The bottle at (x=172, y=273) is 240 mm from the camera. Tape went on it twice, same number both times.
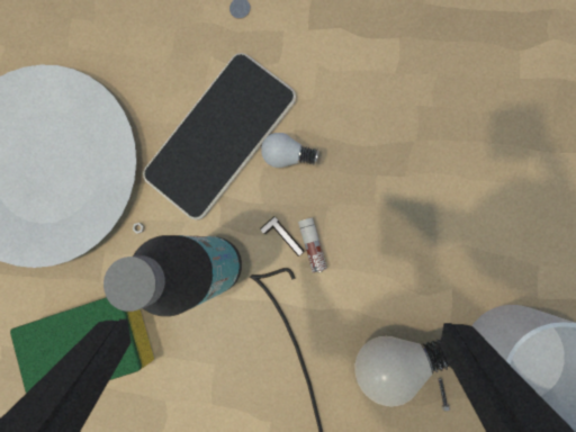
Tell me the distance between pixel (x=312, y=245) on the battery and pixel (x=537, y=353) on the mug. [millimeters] 217 mm
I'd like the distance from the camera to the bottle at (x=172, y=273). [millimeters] 240 mm
